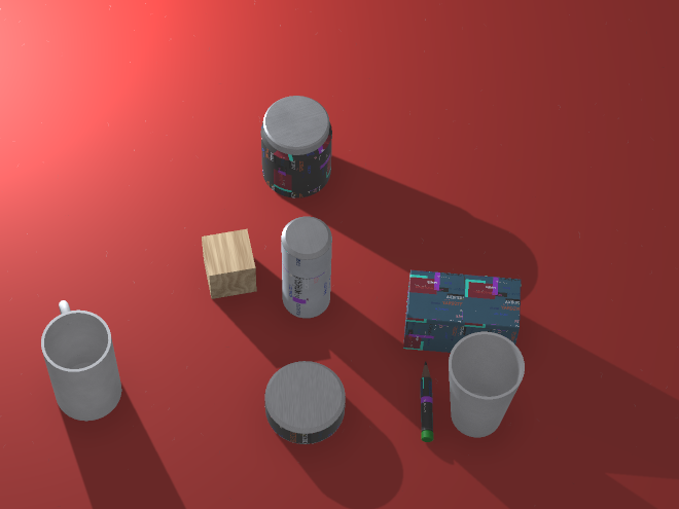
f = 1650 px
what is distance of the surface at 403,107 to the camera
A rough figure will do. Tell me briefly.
Relative to the camera, the surface at 403,107 sits at a depth of 2 metres.
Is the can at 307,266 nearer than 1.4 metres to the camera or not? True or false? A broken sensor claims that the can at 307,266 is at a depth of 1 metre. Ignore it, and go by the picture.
False.
